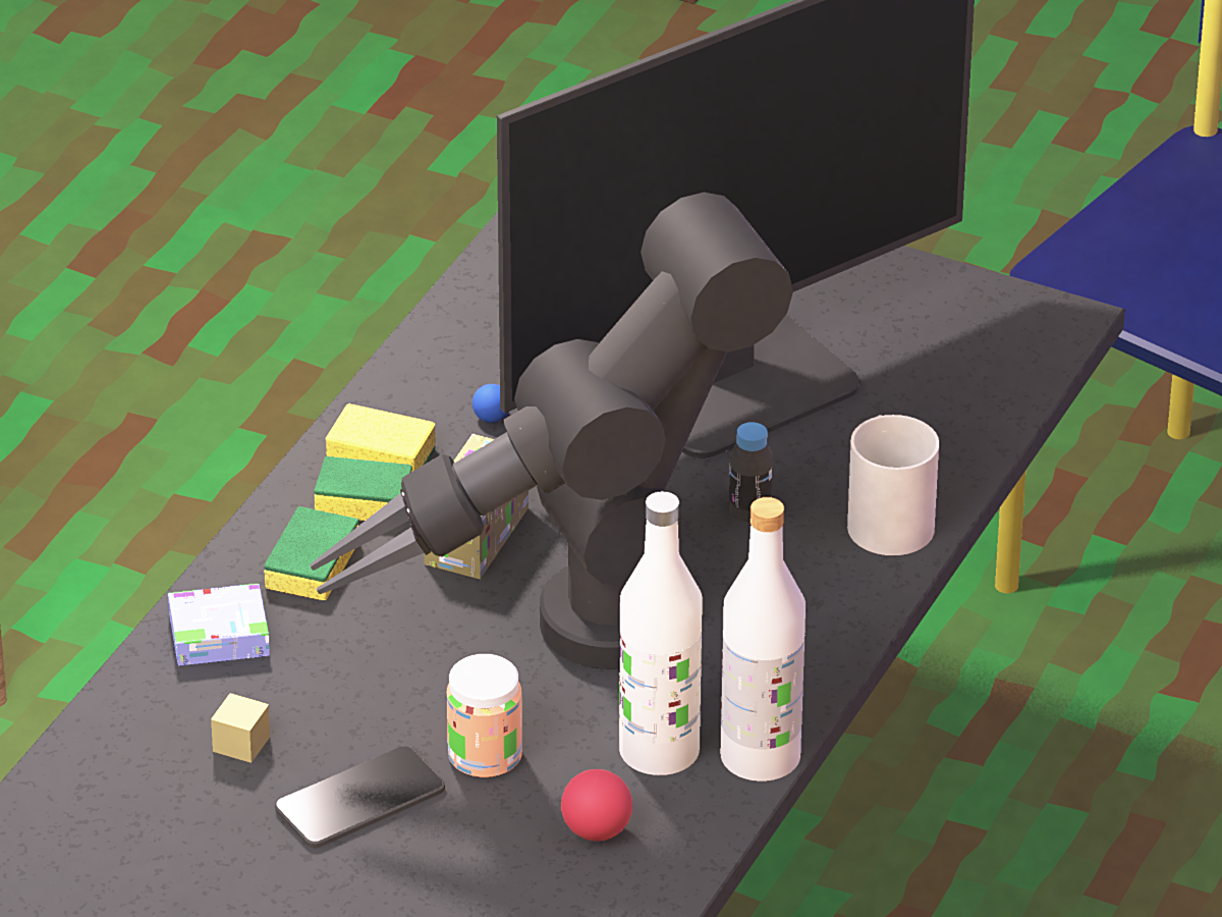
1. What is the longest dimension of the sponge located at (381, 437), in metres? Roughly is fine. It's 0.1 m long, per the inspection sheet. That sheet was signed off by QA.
No need to estimate: it's 0.1 m.
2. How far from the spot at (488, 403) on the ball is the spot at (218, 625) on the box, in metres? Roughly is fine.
I get 0.4 m.
